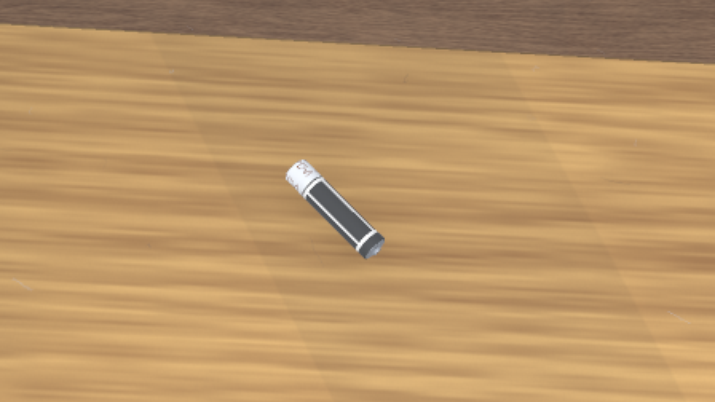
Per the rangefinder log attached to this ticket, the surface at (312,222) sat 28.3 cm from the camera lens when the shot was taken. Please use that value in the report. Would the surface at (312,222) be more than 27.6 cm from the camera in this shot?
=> Yes
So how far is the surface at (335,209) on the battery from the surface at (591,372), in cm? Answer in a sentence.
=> The Euclidean distance from the surface at (335,209) on the battery to the surface at (591,372) measures 11.3 cm.
